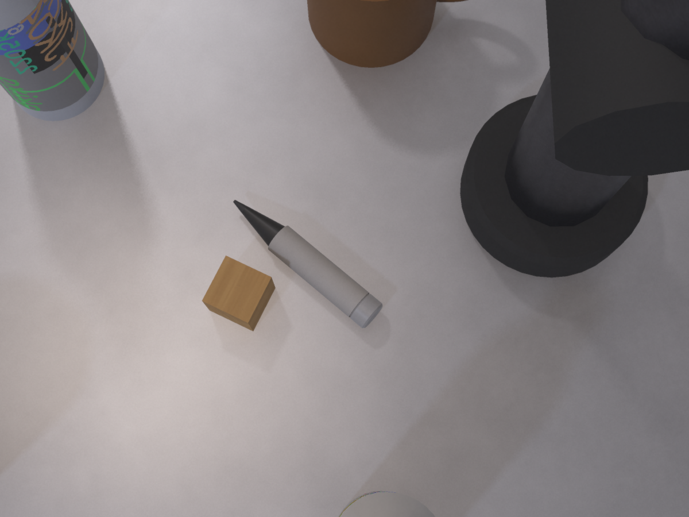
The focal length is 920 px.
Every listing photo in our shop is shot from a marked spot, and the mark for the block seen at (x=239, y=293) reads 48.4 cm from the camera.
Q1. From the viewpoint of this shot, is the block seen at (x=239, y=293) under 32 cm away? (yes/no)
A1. no

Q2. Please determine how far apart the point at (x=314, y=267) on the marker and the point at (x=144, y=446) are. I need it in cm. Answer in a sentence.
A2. The vector from the point at (x=314, y=267) on the marker to the point at (x=144, y=446) has a length of 13.1 cm.

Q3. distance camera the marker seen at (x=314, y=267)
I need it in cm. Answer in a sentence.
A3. The depth of the marker seen at (x=314, y=267) is 49.7 cm.

